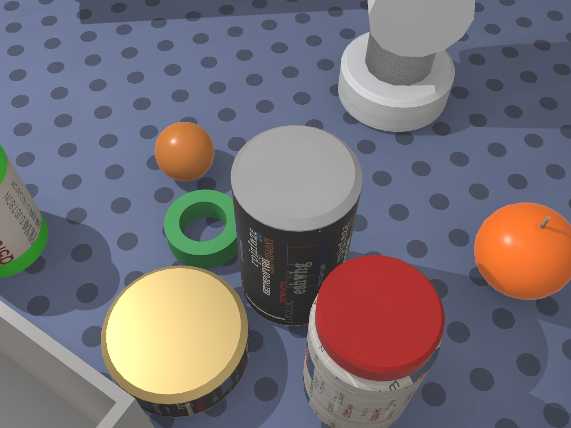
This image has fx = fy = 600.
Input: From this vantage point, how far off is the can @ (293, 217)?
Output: Approximately 28.2 centimeters
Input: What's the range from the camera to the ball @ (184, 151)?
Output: Approximately 41.1 centimeters
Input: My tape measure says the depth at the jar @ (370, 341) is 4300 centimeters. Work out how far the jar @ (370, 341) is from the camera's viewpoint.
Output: Roughly 26.4 centimeters. The 4300 centimeters figure must have the wrong number or unit.
